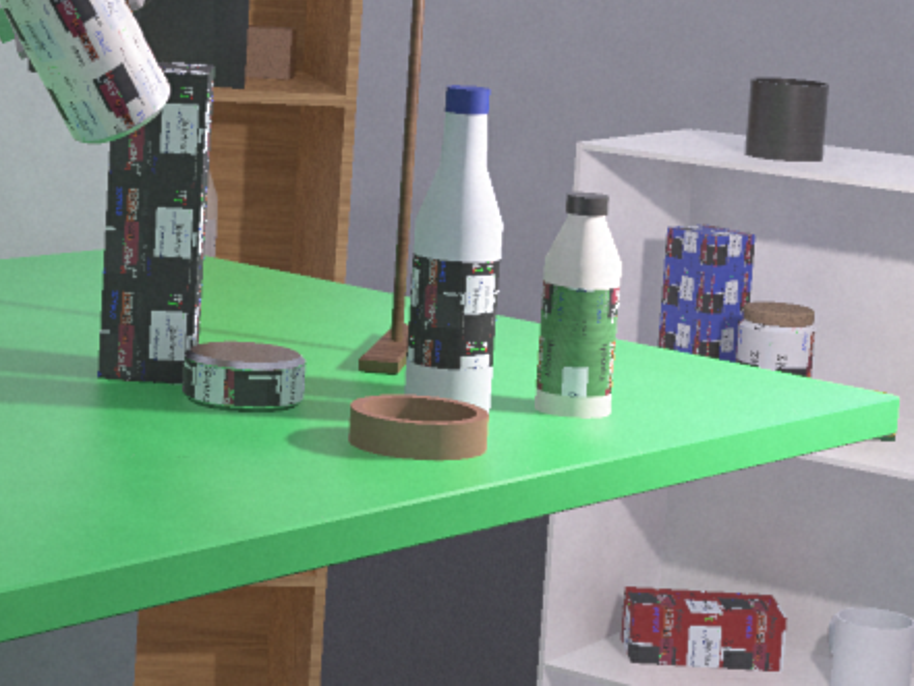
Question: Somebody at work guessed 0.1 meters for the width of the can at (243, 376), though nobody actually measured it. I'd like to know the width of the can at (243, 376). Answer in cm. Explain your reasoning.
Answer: Depth ≈ 195.7 cm
Edge pixels: (183, 377), (303, 377)
Apparent span = 303 − 183 = 120 px
Focal length ≈ 2820 px
Real span = depth × apparent span / focal length = 195.7 × 120 / 2820 = 8.3 cm
